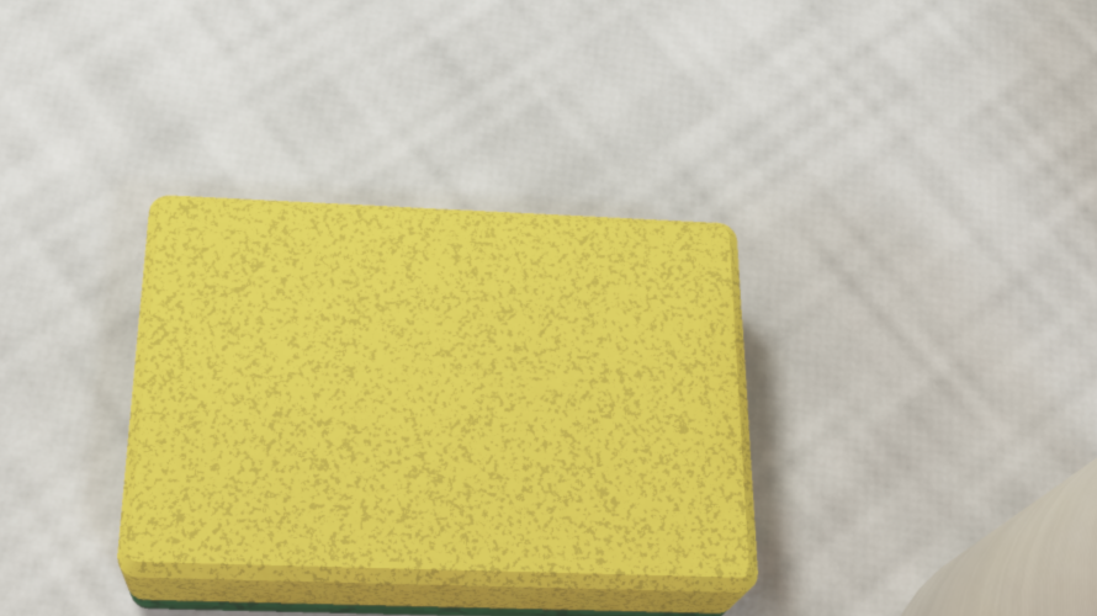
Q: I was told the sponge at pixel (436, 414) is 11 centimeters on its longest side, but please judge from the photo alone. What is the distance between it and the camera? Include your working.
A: Physical size ≈ 10.2 cm
Opposite edges: (132, 401), (747, 415)
Apparent size = sqrt((747 - 132)^2 + (415 - 401)^2) = 615 px
Focal length ≈ 1670 px
Depth = focal length * physical size / apparent size = 1670 * 10.2 / 615 = 27.7 cm
